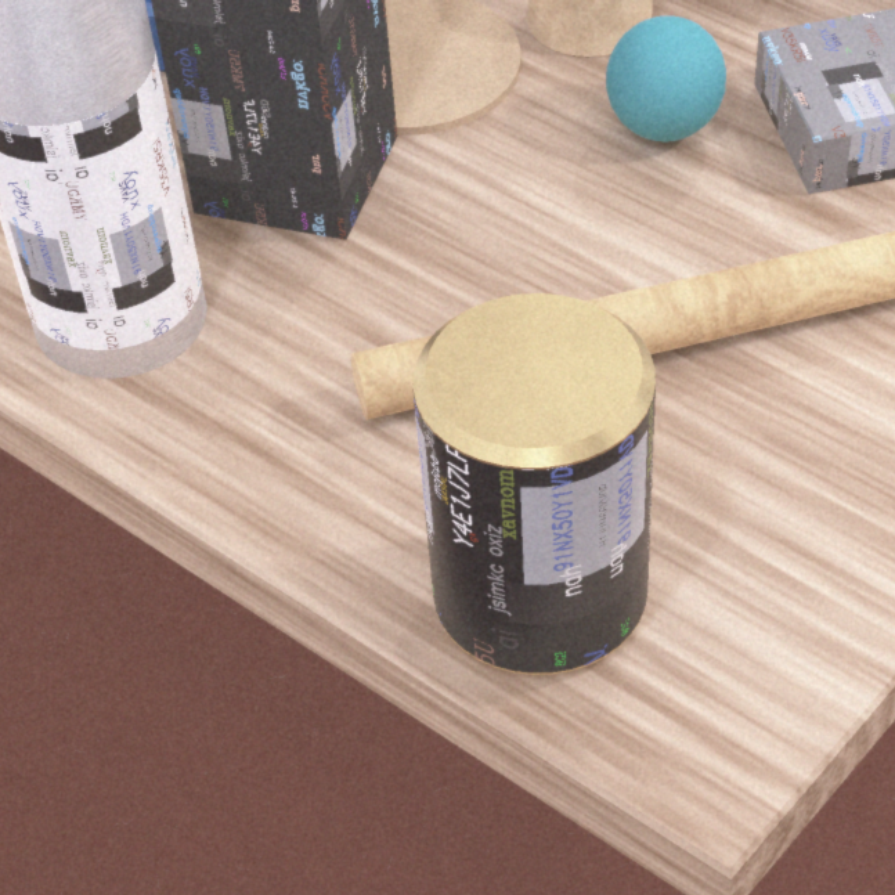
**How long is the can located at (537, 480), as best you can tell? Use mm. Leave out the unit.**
126

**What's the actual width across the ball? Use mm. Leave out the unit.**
48

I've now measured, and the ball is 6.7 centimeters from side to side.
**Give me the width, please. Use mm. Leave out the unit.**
67

